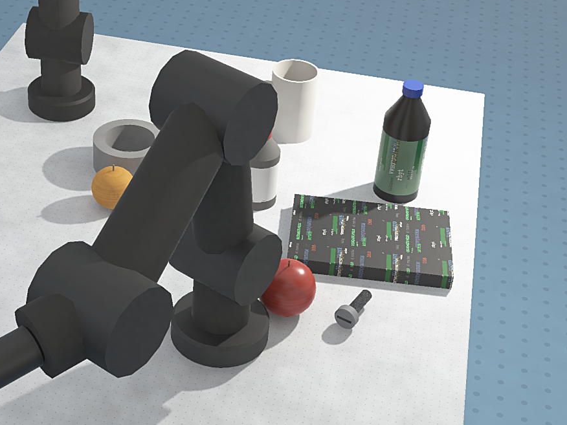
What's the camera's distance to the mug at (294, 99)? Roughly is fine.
181 cm.

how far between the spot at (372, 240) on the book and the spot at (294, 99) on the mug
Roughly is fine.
30 cm.

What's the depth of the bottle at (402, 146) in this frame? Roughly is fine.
169 cm.

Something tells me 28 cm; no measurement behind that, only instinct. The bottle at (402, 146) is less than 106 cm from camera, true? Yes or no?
No.

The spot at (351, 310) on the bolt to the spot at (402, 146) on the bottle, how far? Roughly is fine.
31 cm.

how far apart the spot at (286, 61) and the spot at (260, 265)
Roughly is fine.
56 cm.

